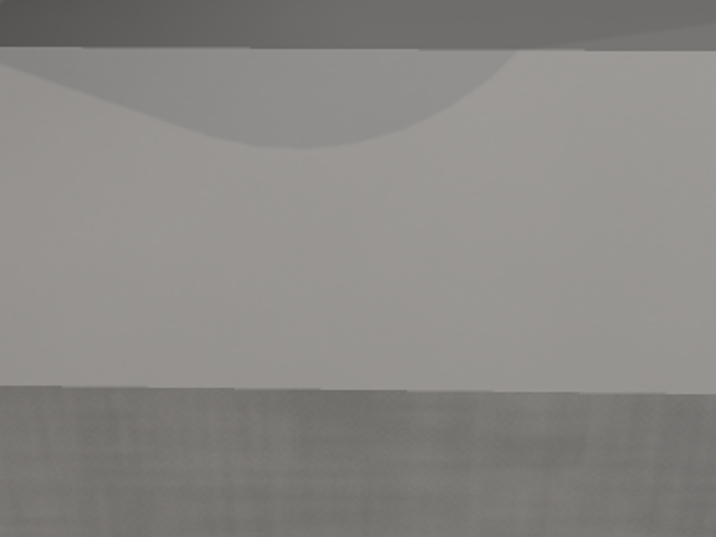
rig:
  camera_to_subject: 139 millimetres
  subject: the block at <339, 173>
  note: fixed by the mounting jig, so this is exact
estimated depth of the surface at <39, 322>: 148 millimetres.
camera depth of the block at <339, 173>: 139 millimetres.
